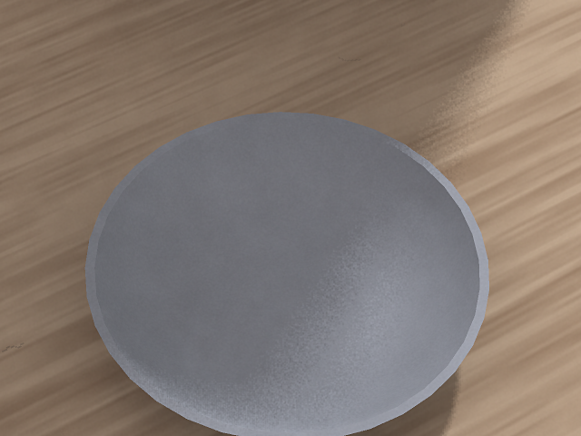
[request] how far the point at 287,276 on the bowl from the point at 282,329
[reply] Approximately 2.1 cm
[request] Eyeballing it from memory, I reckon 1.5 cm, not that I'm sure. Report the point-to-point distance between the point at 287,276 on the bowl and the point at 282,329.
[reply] Approximately 2.1 cm
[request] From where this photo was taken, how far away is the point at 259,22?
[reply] Approximately 59.9 cm
